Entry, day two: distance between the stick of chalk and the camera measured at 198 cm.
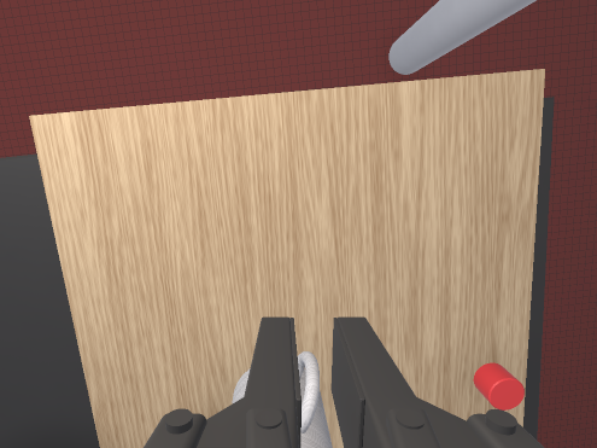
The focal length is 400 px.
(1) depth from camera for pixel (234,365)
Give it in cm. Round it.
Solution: 35 cm.
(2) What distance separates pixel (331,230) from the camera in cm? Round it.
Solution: 34 cm.
